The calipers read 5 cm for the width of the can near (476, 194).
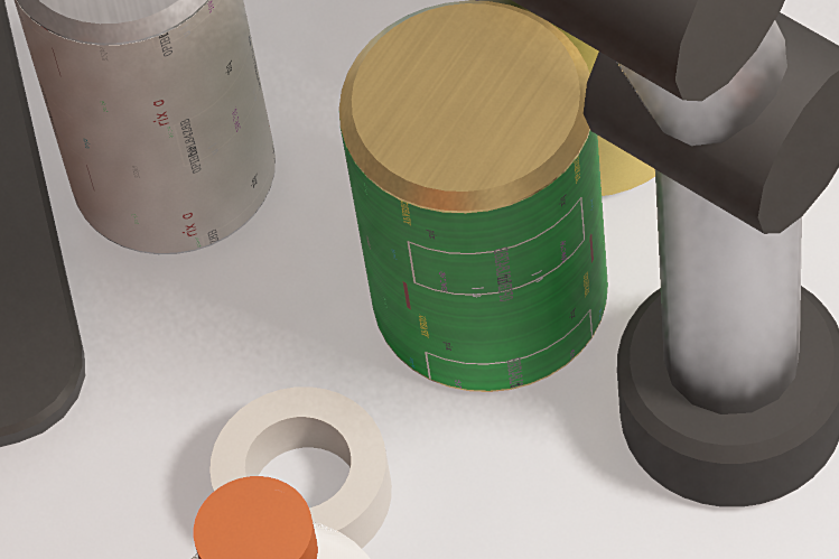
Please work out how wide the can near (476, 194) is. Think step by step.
True size ≈ 5.0 cm (as stated)
No estimate is needed, so the answer is 5.0 cm.
